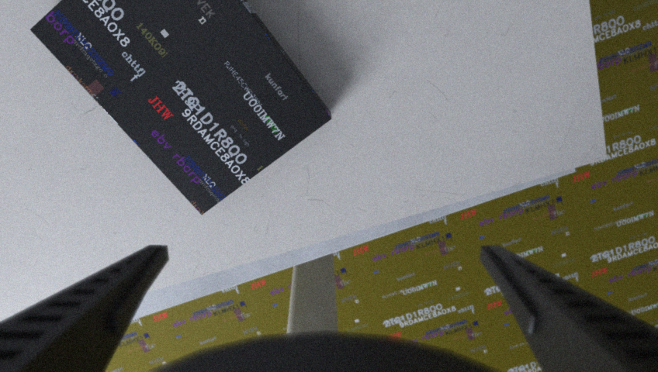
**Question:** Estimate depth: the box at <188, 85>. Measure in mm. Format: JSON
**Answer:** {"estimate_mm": 345}

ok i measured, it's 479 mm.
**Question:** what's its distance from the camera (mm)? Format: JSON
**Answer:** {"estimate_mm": 479}

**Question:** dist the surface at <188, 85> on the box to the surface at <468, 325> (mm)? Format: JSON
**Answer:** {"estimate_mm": 1953}

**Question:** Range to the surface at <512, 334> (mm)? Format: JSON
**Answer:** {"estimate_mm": 2143}

